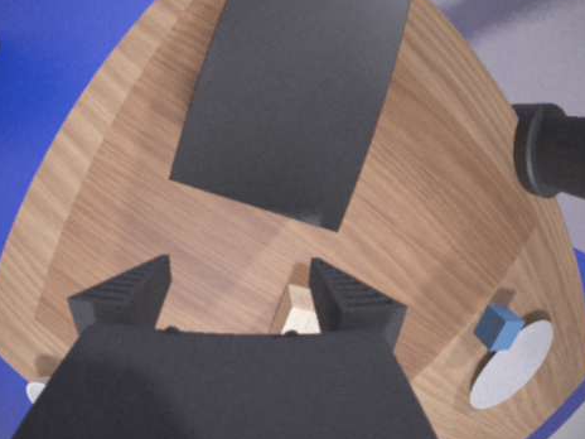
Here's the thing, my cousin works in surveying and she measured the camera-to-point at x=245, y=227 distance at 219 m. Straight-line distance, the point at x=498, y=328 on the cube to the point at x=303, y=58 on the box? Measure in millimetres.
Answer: 298 millimetres
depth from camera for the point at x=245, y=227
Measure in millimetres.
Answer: 219 m can't be right. It looks like about 219 millimetres.
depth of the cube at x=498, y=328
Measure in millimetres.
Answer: 245 millimetres
